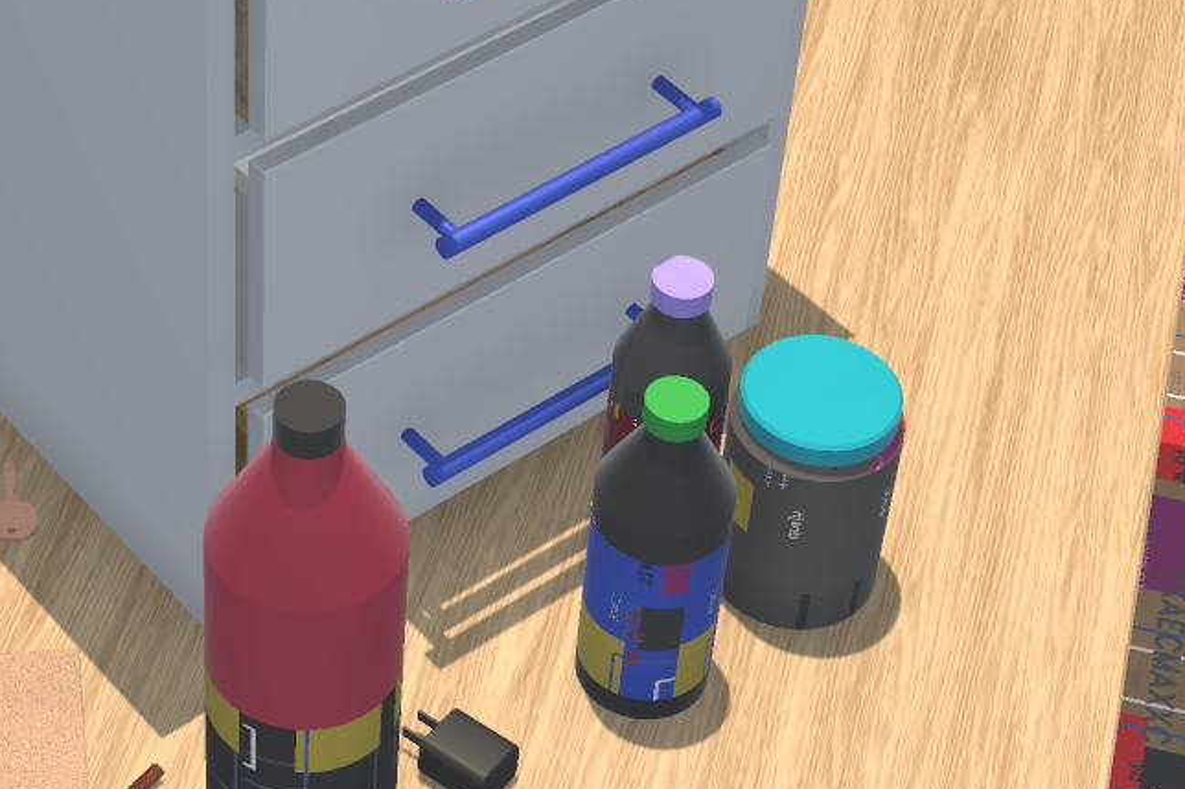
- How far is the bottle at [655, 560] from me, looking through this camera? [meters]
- 1.53 metres
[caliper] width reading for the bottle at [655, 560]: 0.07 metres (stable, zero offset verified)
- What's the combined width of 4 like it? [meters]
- 0.28 metres
